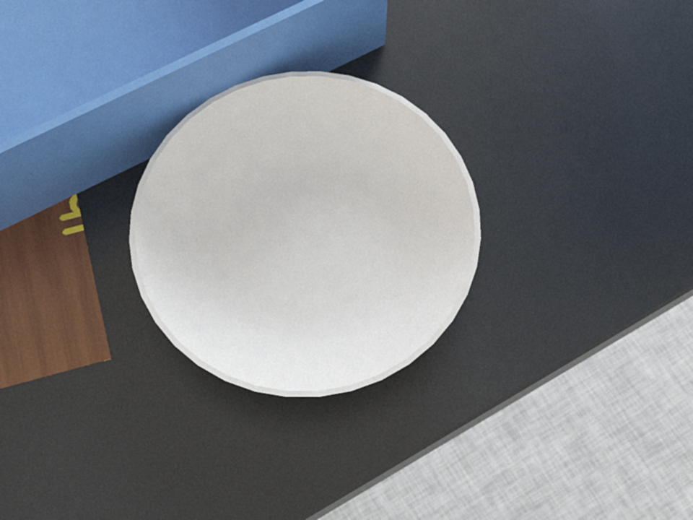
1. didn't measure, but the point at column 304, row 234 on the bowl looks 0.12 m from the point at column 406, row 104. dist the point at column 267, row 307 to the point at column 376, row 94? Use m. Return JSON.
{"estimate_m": 0.133}
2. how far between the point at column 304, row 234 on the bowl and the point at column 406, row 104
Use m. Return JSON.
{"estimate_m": 0.091}
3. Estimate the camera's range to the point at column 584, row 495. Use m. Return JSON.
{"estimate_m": 1.45}
